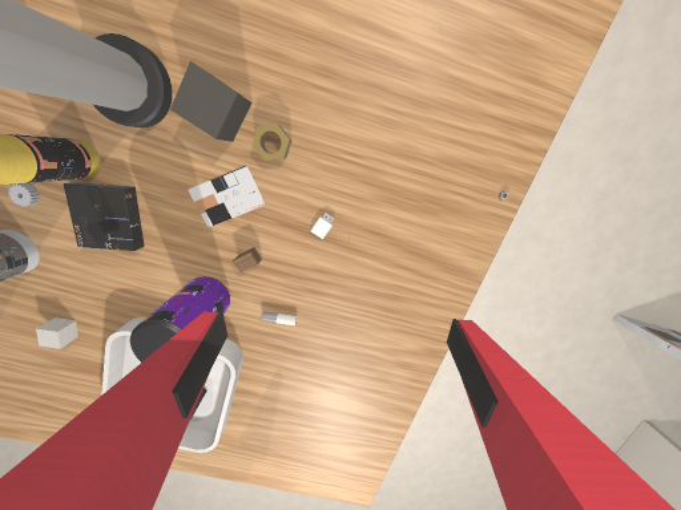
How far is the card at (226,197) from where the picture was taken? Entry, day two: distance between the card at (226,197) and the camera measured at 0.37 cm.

I think there's been a mix-up: it looks like 0.37 m, not 0.37 cm.

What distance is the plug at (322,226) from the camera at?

It's roughly 0.376 m from the lens.

